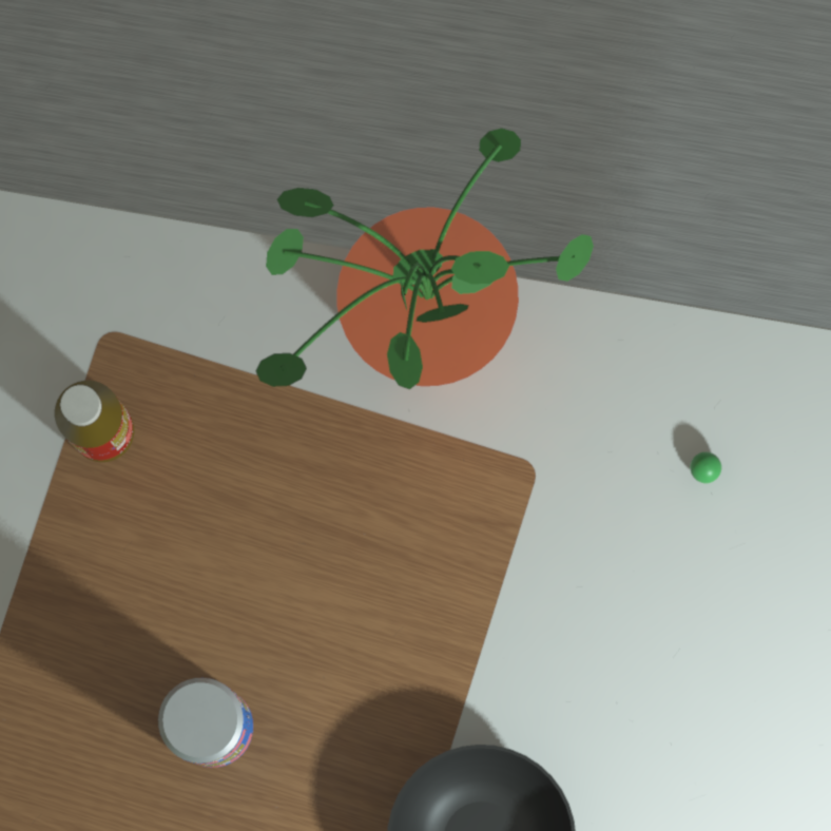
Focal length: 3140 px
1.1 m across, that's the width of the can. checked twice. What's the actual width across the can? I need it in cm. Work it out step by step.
1.1 m can't be right, so I'll go by the picture.
Distance ≈ 244.7 cm
Edge pixels: (163, 701), (248, 744)
Apparent size = √((248 - 163)² + (744 - 701)²) = 95 px
Actual size = distance · apparent size / focal length = 244.7 · 95 / 3140 = 7.4 cm
